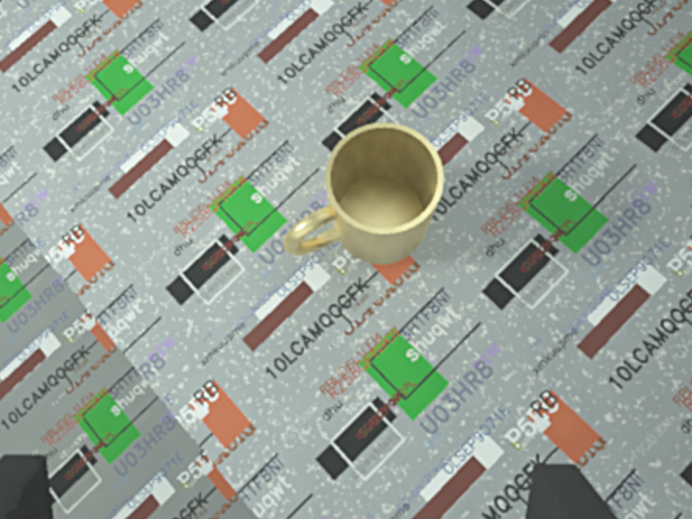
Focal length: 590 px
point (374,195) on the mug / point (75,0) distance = 30.9 cm
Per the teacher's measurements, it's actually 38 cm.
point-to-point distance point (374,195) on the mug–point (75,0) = 38 cm
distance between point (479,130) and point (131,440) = 112.6 cm
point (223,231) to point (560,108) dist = 32.2 cm
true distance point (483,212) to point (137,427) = 108.9 cm
